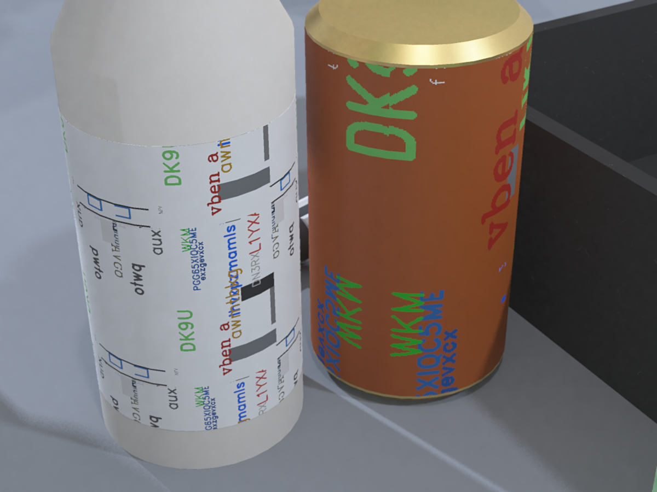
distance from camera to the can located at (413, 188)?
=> I'd say 32.9 centimeters.
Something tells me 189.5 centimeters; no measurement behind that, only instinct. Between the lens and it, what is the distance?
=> Depth: 32.9 centimeters.
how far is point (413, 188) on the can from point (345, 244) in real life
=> About 3.1 centimeters, straight-line.
